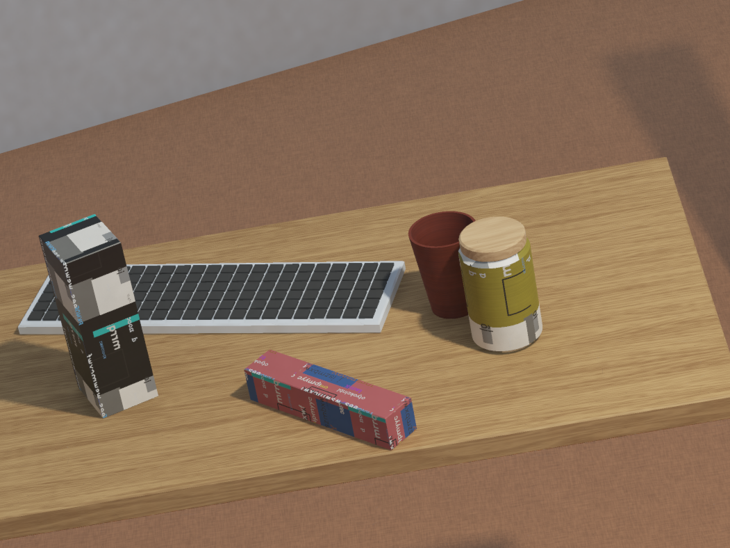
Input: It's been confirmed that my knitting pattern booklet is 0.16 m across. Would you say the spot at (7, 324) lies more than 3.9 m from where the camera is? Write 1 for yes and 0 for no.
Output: 0
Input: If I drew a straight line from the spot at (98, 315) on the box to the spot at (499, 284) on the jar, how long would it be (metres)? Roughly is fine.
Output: 0.4 m
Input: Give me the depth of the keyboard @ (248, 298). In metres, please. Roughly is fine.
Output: 3.1 m
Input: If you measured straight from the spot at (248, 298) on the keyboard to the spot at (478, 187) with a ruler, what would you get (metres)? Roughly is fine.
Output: 2.1 m
